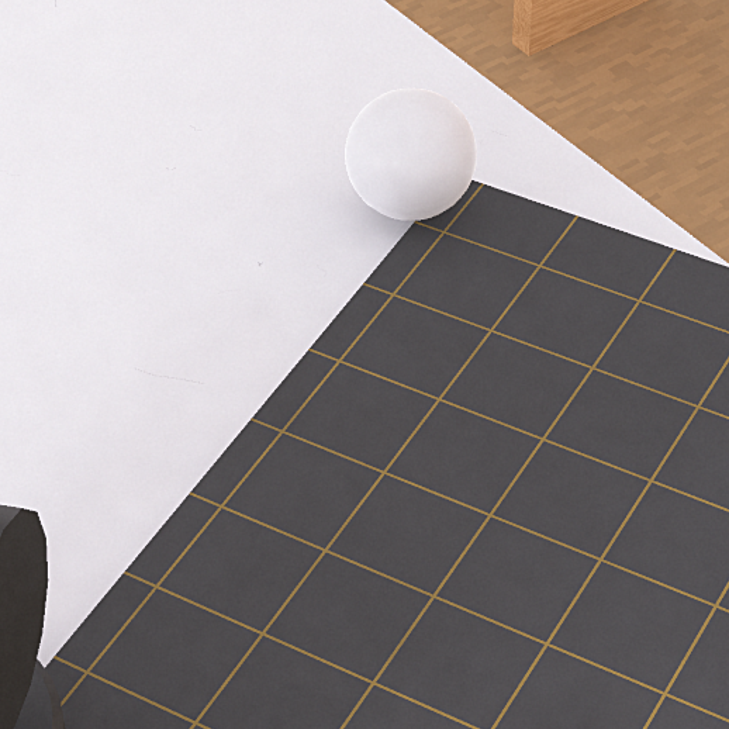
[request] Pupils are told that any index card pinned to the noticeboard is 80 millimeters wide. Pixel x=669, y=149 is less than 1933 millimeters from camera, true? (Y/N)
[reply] N.
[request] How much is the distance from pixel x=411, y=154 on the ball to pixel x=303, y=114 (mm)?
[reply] 133
